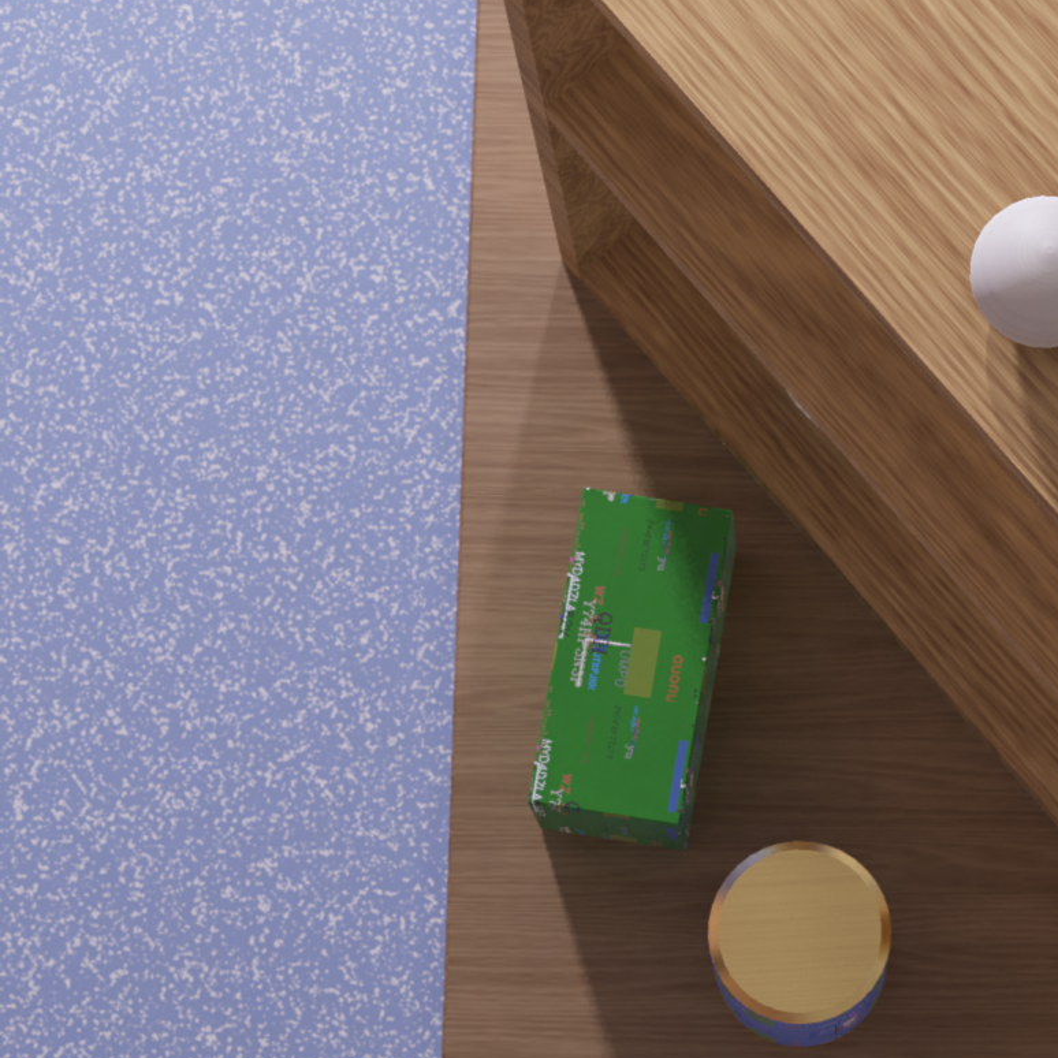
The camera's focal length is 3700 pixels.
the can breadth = 0.073 meters
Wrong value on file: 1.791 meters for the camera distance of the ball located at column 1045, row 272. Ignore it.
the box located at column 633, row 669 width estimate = 0.068 meters
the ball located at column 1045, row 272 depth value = 1.15 meters
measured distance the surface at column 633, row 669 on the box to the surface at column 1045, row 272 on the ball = 0.452 meters
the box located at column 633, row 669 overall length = 0.146 meters
